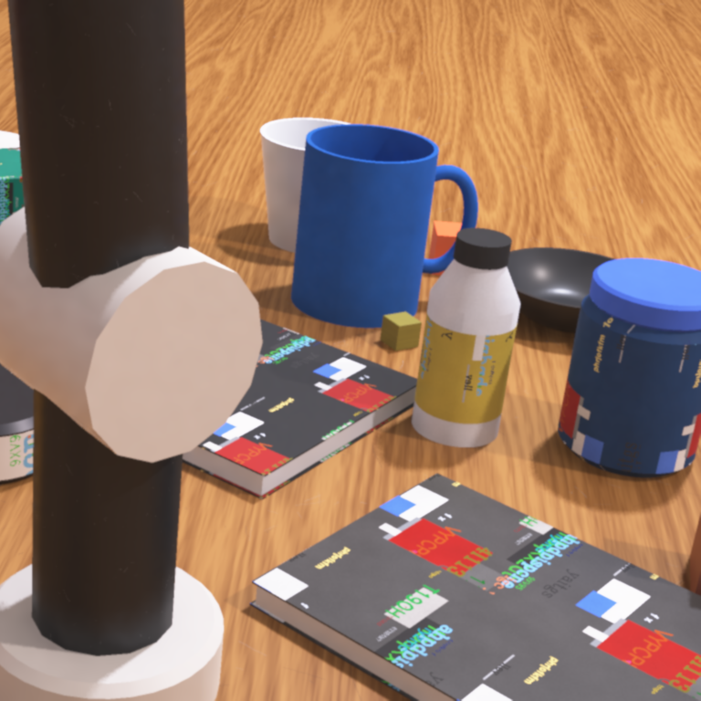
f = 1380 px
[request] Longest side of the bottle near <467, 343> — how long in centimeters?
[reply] I make the bottle near <467, 343> about 12.3 centimetres.
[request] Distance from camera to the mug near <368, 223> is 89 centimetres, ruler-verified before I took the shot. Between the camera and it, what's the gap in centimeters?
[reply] The depth is 89 centimetres.
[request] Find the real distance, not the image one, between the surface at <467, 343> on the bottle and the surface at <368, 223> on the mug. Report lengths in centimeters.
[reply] It comes to 16.3 centimetres.
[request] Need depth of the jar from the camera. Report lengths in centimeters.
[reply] It's 73.1 centimetres away.
